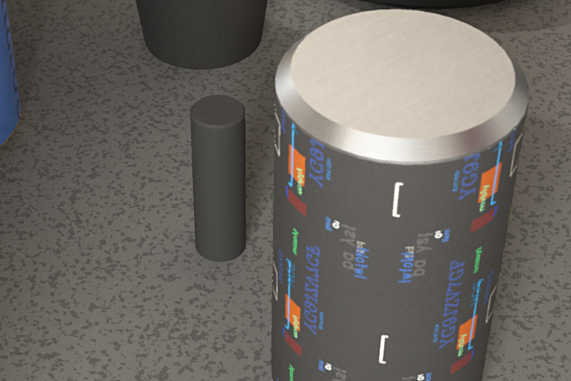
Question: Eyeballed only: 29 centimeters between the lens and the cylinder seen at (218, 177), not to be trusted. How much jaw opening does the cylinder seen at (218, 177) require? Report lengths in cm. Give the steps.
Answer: Distance from the camera: about 44.1 cm
Edge pixels: (192, 178), (245, 177)
Apparent size = sqrt((245 - 192)^2 + (178 - 177)^2) = 53 px
Focal length: about 1300 px
Actual size = distance from the camera * apparent size / focal length = 44.1 * 53 / 1300 = 1.8 cm
